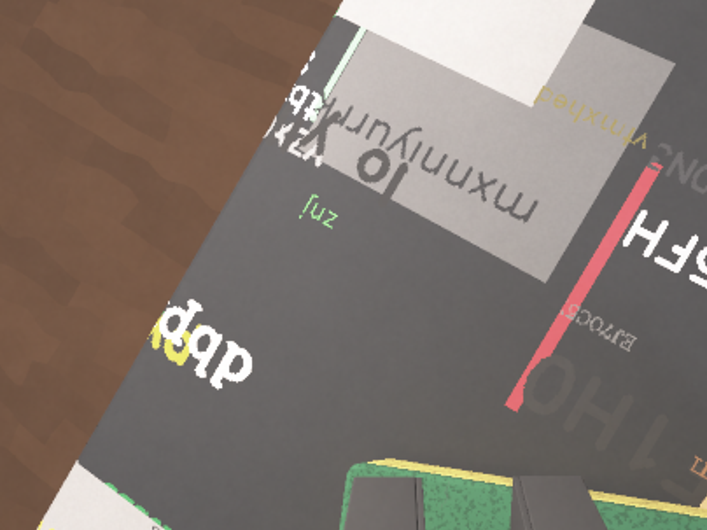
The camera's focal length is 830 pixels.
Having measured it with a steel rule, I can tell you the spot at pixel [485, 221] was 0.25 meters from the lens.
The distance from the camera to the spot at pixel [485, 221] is 0.25 meters.
